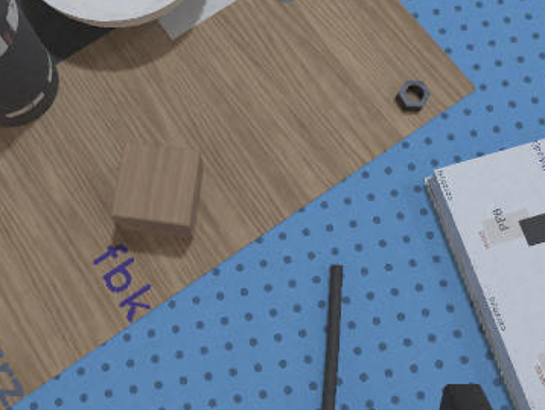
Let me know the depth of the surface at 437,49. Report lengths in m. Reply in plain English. Measured from the camera, the surface at 437,49 is 0.37 m away.
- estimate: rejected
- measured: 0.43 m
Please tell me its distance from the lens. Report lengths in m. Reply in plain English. The distance between the lens and the surface at 437,49 is 0.43 m.
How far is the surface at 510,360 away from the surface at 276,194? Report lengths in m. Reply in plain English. The Euclidean distance from the surface at 510,360 to the surface at 276,194 measures 0.17 m.
